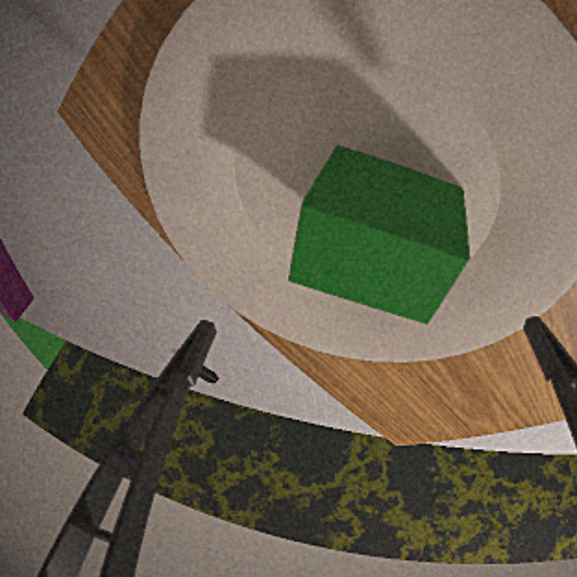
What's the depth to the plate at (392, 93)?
11.2 cm.

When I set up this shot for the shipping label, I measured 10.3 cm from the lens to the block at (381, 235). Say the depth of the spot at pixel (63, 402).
64 cm.

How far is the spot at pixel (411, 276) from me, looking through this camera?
11 cm.

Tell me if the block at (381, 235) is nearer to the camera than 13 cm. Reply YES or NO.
YES.

